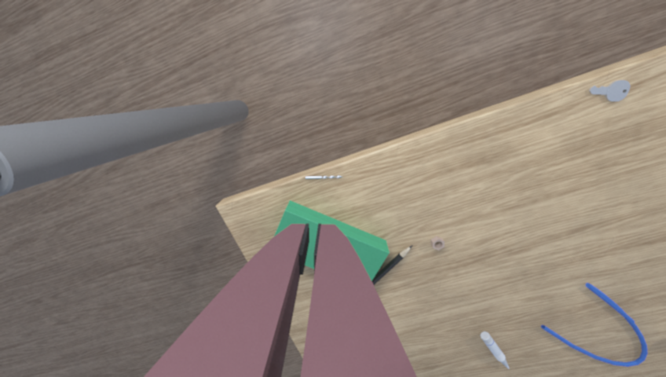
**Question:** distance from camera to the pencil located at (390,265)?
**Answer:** 0.38 metres.

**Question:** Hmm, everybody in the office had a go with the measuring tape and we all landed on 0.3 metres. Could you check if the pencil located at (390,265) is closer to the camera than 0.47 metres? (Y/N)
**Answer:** Y.

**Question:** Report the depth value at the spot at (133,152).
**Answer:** 0.44 metres.

